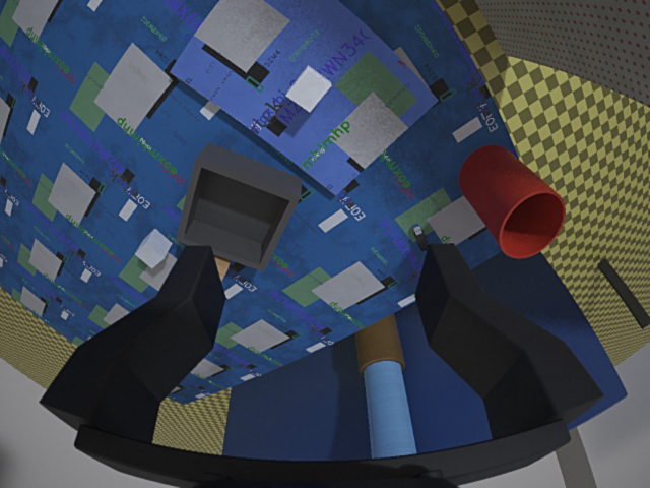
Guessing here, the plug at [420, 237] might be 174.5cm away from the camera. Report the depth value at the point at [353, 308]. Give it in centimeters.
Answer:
48 cm
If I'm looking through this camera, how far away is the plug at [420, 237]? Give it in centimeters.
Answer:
38.6 cm
